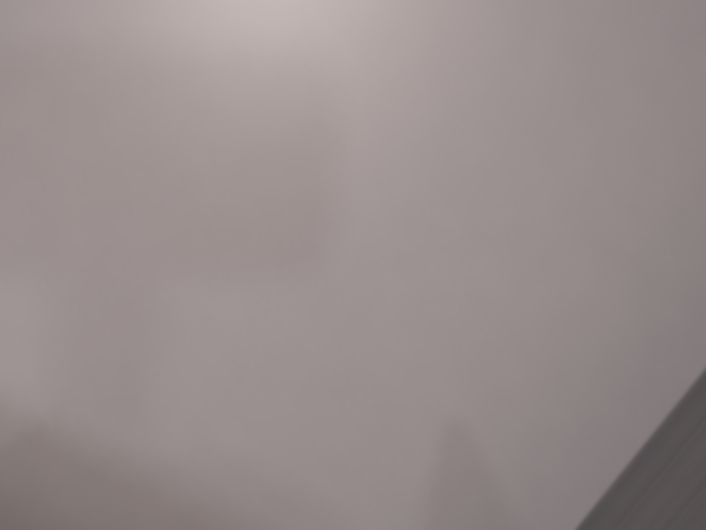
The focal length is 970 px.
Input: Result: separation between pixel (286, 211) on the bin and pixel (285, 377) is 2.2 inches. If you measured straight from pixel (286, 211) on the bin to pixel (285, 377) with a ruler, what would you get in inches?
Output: 2.2 inches
